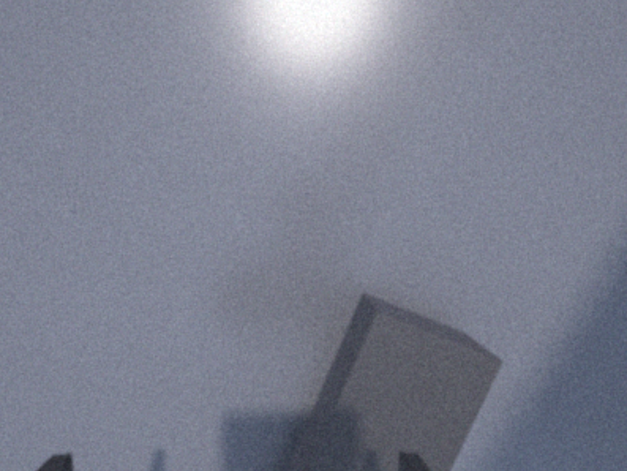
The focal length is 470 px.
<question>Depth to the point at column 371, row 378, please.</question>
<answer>15.3 centimeters from the camera.</answer>
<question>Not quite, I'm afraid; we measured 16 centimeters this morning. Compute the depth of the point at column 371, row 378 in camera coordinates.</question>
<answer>That's 16 centimeters.</answer>
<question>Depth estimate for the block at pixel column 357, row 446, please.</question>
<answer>That's 16.1 centimeters.</answer>
